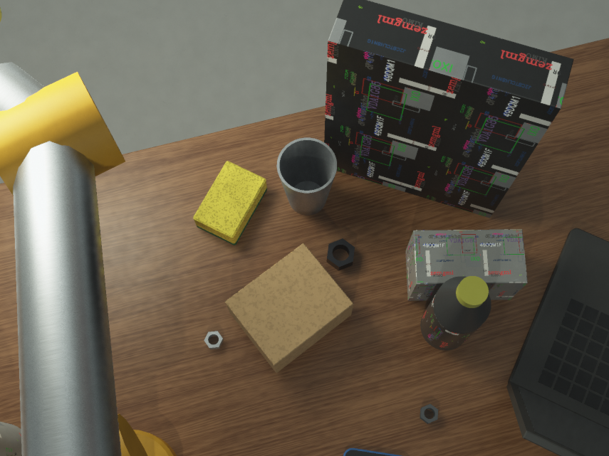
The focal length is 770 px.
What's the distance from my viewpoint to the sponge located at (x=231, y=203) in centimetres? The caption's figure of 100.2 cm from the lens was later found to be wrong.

It's about 94.3 cm away.

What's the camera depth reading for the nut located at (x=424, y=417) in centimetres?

It's about 87.8 cm away.

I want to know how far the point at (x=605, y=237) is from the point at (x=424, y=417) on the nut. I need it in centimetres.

approx 32.4 cm

